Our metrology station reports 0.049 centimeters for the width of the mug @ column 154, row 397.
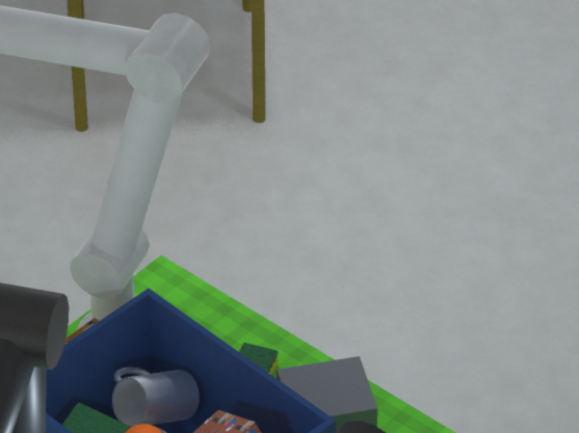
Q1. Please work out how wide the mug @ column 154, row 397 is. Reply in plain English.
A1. That 0.049 centimeters doesn't fit this picture. I'd estimate 8 centimeters.

